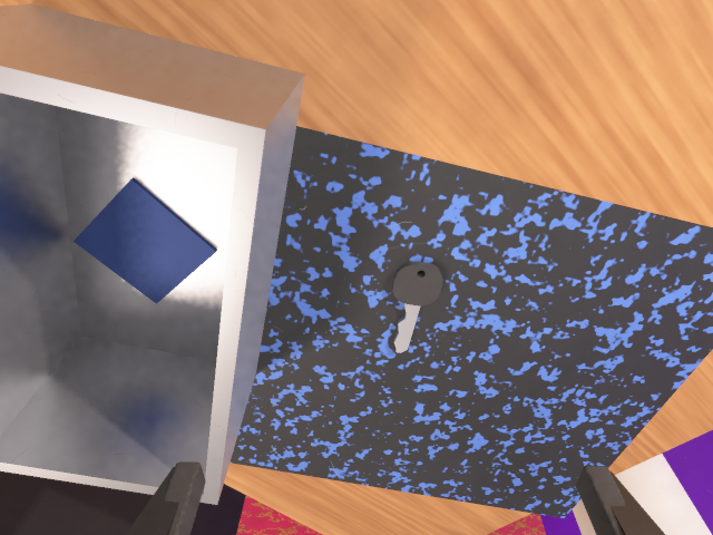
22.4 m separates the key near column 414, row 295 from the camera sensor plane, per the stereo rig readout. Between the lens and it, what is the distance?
It looks closer to 22.4 centimetres, so I'd double-check that 22.4 m.
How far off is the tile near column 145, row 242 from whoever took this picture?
21 centimetres.
